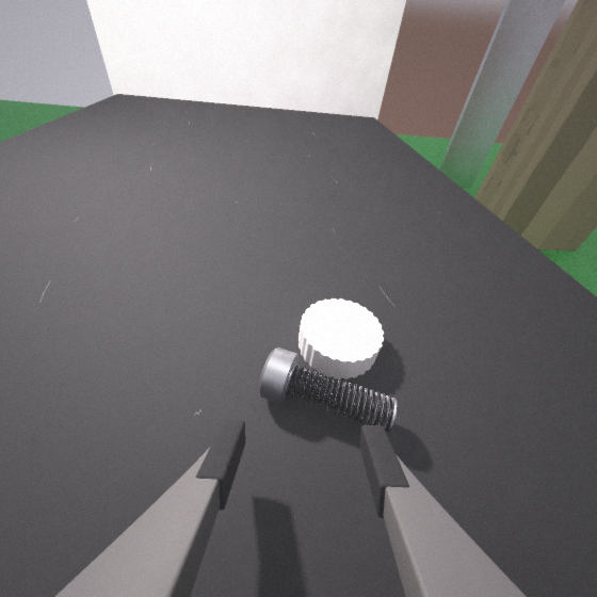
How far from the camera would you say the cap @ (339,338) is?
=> 193 mm.
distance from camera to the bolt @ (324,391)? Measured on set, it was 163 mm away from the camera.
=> 163 mm.
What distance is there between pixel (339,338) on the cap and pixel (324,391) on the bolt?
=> 42 mm.
